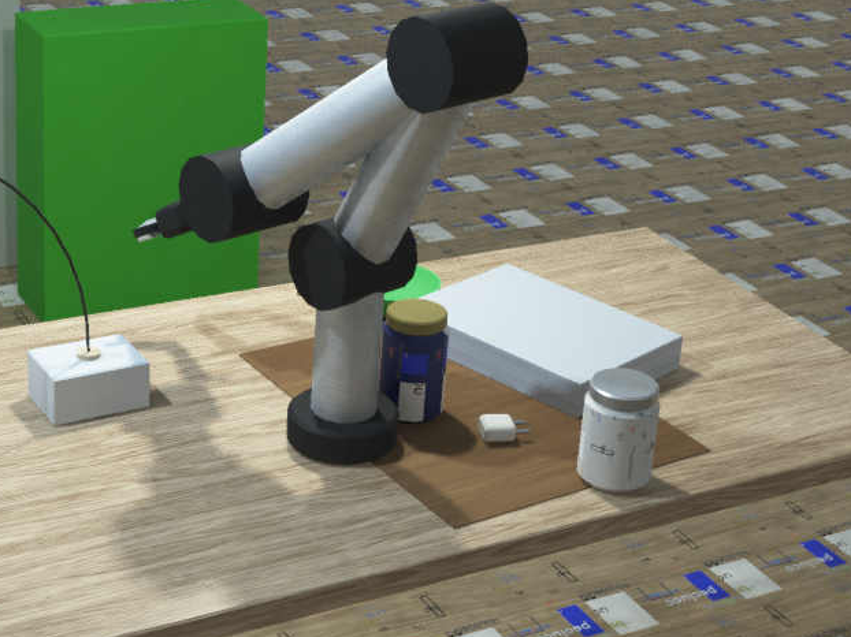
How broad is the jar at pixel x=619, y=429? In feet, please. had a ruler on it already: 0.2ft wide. 0.2ft
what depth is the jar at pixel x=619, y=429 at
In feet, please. 5ft
